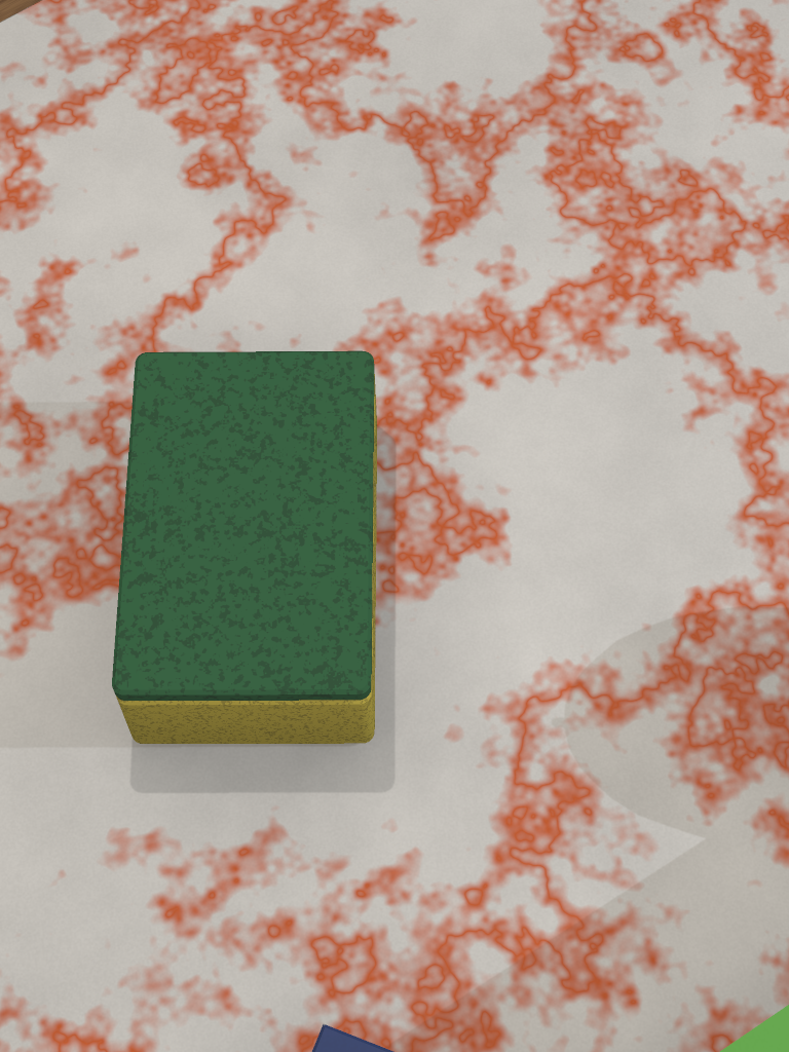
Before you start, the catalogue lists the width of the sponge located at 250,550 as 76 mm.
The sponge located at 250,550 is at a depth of 582 mm.
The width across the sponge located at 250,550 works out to 76 mm.
